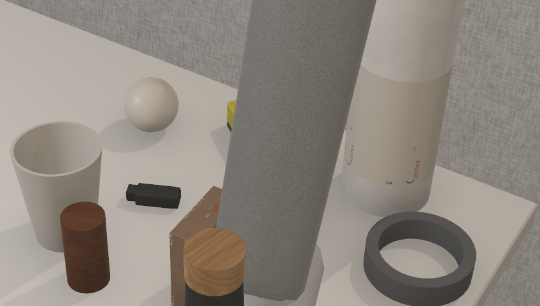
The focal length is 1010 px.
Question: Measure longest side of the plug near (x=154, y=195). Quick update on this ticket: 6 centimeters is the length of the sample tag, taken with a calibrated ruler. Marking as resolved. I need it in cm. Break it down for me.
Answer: Depth ≈ 95.7 cm
Edges: (126, 192), (180, 198)
Span in the image = √((180 - 126)² + (198 - 192)²) = 54 px
Physical span = depth · span in the image / focal length = 95.7 · 54 / 1010 = 5.1 cm
